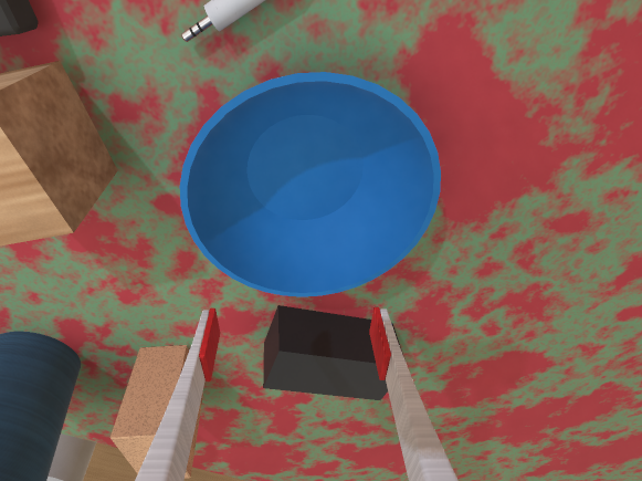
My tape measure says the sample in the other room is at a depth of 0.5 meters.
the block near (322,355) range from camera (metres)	0.23
